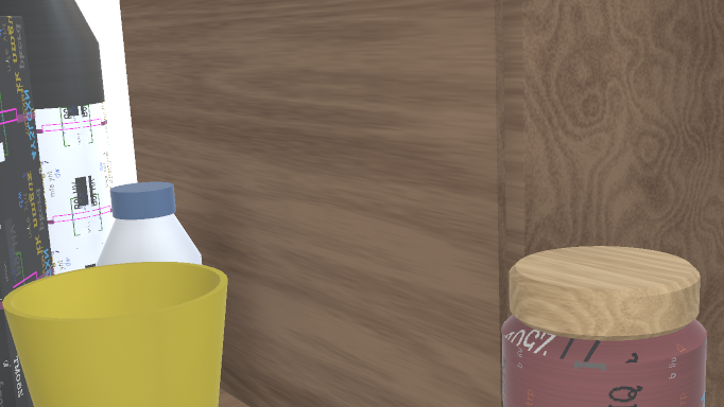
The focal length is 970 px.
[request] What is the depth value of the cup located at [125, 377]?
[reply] The depth at the cup located at [125, 377] is 14.4 inches.
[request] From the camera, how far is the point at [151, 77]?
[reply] Measured from the camera, the point at [151, 77] is 21.4 inches away.
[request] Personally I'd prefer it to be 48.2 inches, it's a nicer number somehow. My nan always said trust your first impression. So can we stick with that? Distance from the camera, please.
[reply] The camera is separated from the point at [151, 77] by 21.4 inches.
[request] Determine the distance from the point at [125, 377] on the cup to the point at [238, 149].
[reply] Going straight from the point at [125, 377] on the cup to the point at [238, 149] covers 5.5 inches.
